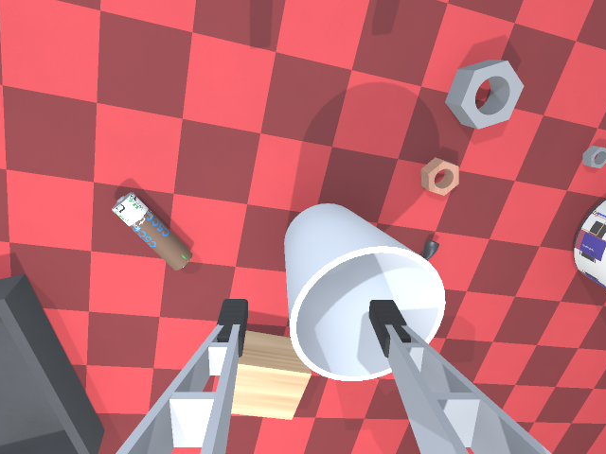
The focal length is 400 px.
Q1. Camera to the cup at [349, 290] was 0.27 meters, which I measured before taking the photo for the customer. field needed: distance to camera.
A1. Using the given value, 0.27 meters.

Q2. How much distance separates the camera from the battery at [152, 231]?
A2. 0.237 meters from the camera.

